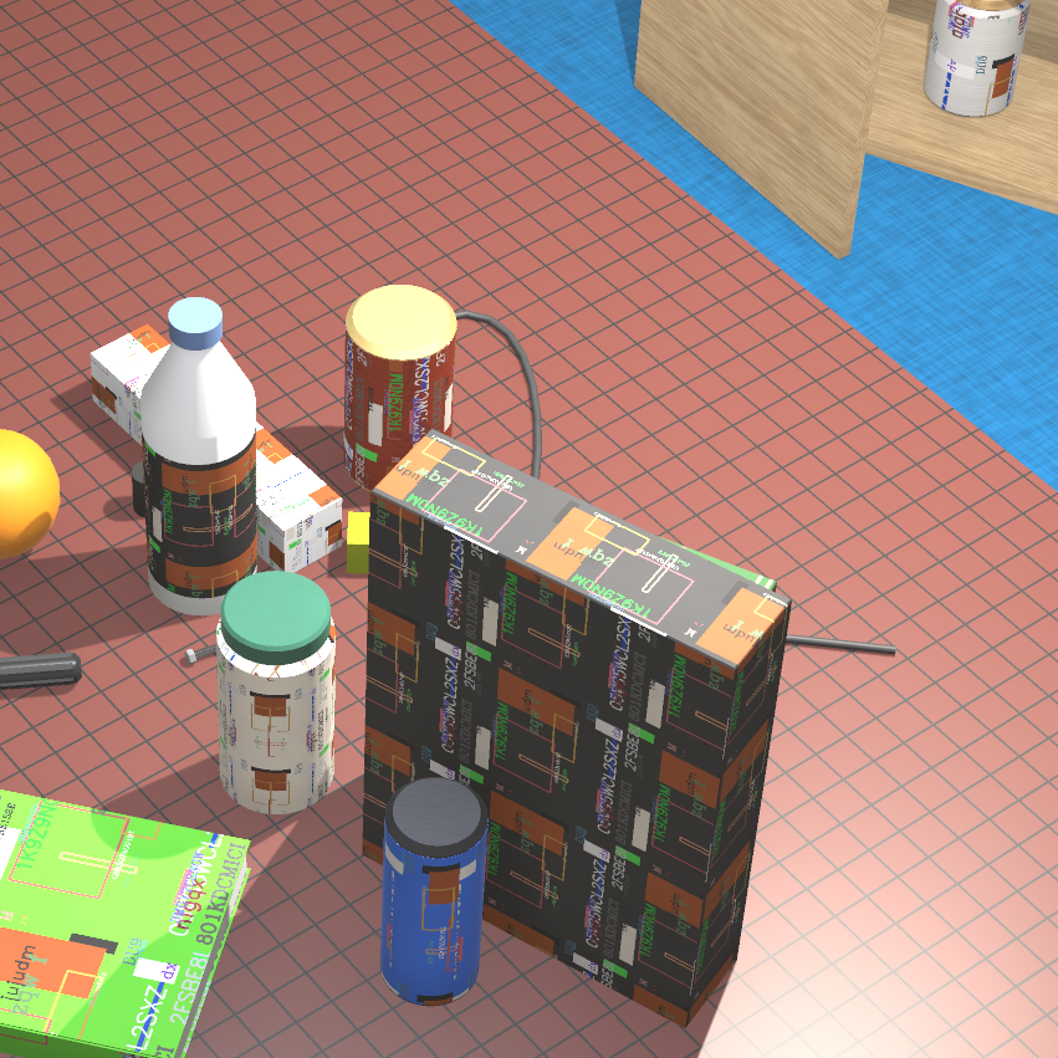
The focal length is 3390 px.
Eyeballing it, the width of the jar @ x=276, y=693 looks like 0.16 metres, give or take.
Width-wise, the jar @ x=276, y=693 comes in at 0.06 metres.
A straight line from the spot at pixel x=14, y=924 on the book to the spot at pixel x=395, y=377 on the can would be 0.41 metres long.
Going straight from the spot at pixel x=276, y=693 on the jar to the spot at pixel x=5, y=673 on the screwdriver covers 0.21 metres.
